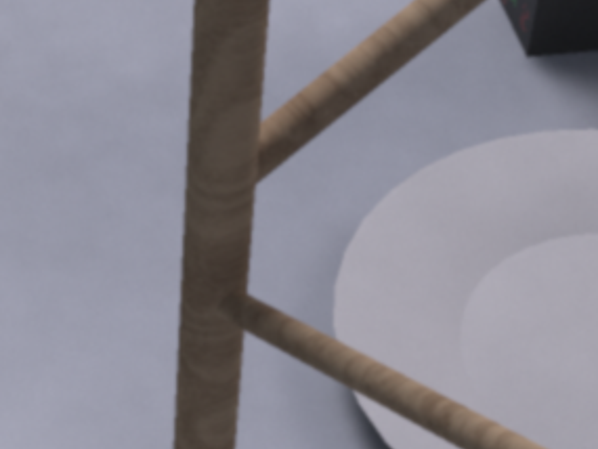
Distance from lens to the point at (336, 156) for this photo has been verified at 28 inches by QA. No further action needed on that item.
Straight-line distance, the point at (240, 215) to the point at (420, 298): 12 inches.
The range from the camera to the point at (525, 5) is 30 inches.
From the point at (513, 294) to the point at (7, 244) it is 7 inches.
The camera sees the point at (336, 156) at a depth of 28 inches.
